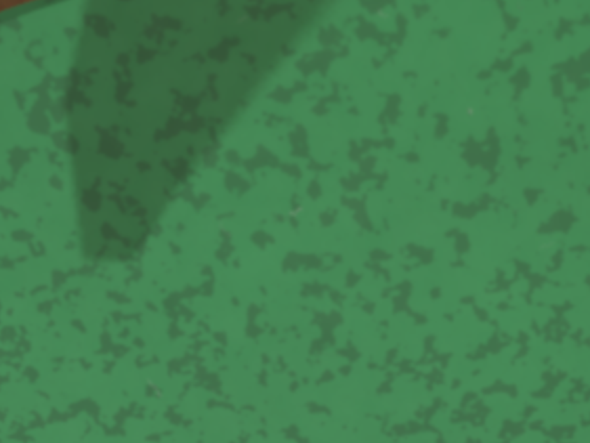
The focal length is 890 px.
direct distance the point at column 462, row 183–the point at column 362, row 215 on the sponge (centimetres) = 1.1
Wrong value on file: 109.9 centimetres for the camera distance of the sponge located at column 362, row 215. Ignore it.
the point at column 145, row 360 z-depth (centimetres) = 10.2
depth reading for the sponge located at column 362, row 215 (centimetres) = 9.4
